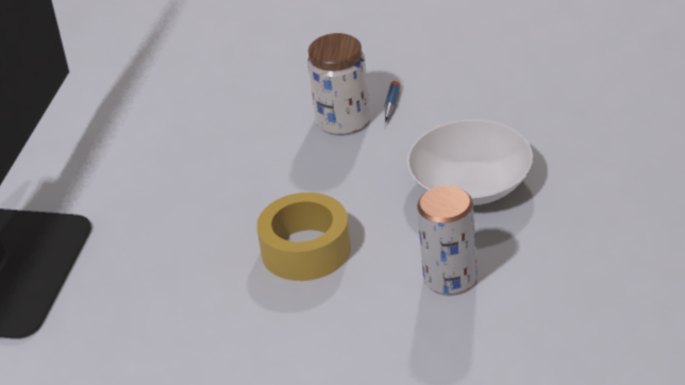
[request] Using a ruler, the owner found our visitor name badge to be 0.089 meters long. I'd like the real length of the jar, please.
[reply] Approximately 0.14 meters.
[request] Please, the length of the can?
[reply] Approximately 0.13 meters.
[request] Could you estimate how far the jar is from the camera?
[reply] Approximately 2.14 meters.
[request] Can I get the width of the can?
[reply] Approximately 0.06 meters.
